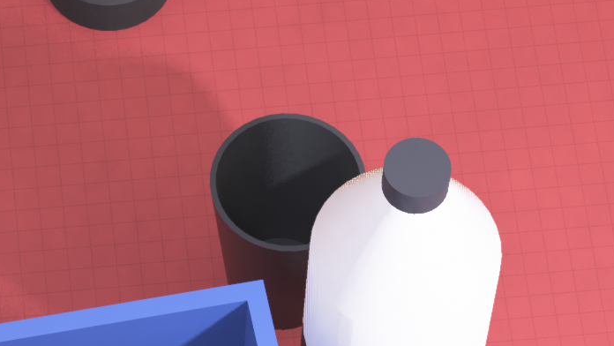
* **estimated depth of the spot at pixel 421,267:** 1.62 metres
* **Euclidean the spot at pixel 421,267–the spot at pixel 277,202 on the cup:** 0.28 metres
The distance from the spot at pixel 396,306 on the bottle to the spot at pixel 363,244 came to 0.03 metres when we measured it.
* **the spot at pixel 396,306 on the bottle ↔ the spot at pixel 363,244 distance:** 0.03 metres
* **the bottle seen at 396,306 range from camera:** 1.48 metres
